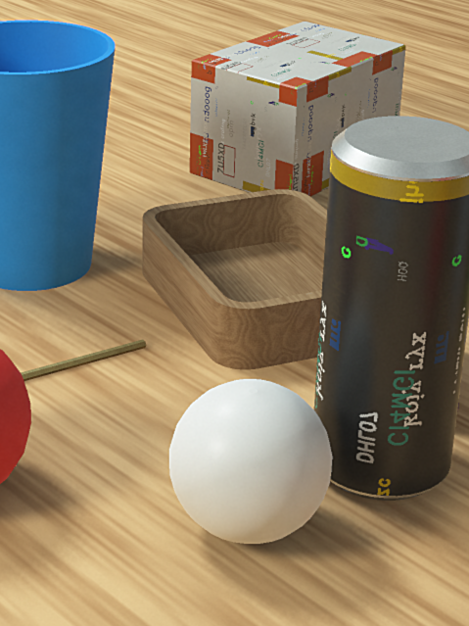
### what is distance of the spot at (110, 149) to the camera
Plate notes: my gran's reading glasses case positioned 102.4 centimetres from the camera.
The range from the camera to the spot at (110, 149) is 81.5 centimetres.

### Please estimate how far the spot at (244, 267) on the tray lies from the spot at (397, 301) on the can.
The direct distance between the spot at (244, 267) on the tray and the spot at (397, 301) on the can works out to 21.3 centimetres.

